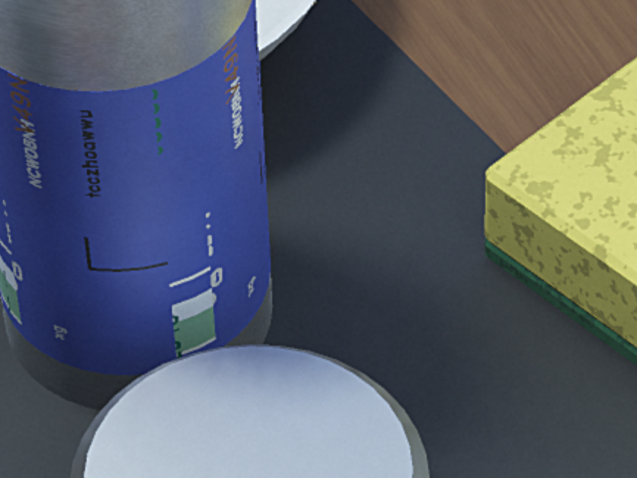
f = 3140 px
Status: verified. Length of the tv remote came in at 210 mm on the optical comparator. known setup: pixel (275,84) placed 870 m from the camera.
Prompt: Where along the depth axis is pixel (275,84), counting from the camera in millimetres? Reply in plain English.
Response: About 872 mm, going by the photo. Is 870 m a typo?

